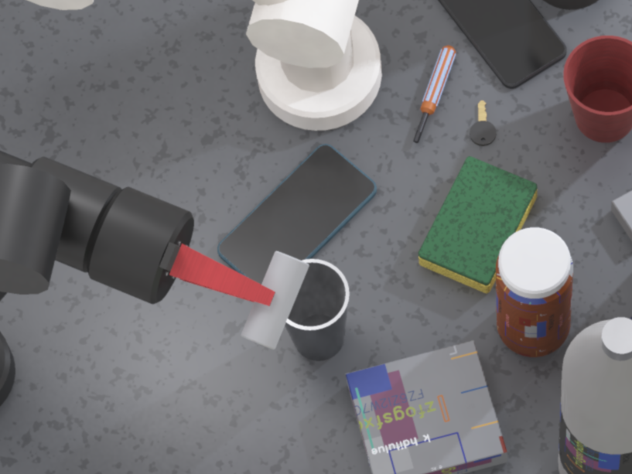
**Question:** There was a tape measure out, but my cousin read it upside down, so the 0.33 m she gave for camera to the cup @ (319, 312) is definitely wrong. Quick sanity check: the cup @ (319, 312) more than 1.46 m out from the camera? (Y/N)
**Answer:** Y

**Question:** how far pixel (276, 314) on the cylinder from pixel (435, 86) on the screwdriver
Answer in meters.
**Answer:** approximately 0.47 m

